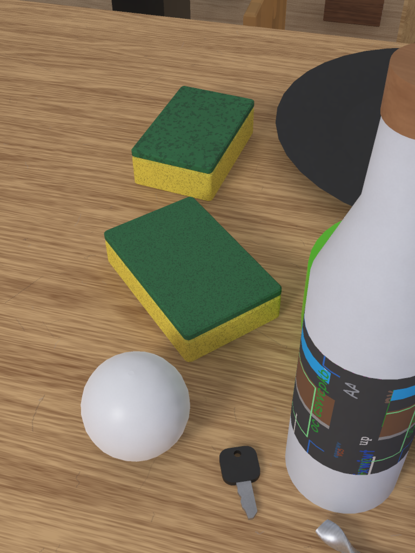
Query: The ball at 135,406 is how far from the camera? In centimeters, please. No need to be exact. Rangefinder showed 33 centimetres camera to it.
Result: 33
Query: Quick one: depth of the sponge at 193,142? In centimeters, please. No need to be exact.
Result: 51
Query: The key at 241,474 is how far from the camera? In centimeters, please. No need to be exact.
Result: 36
